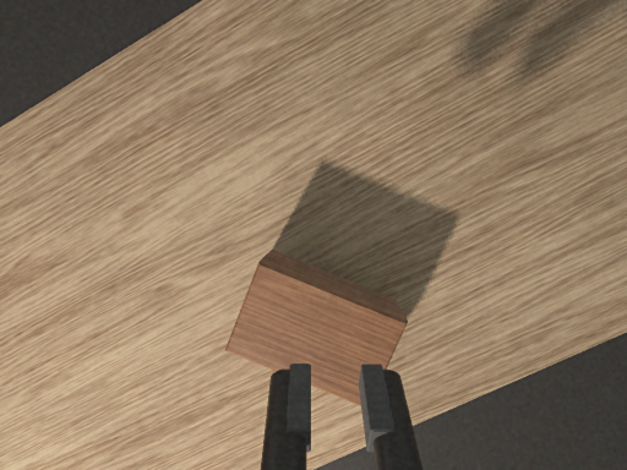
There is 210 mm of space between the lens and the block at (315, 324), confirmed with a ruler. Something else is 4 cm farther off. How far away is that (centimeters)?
That comes to 25 cm.
